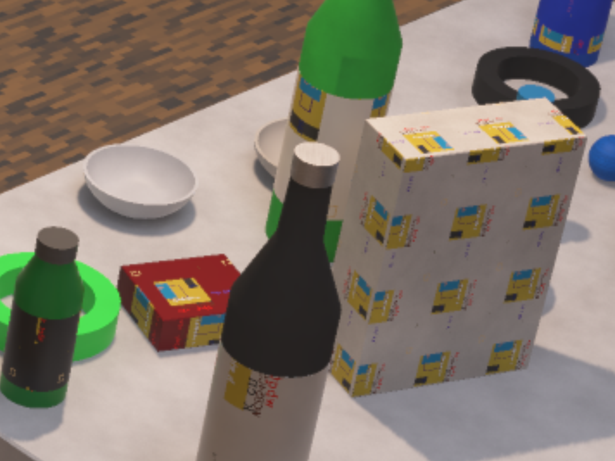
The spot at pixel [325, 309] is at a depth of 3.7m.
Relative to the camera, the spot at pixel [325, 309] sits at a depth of 3.7m.
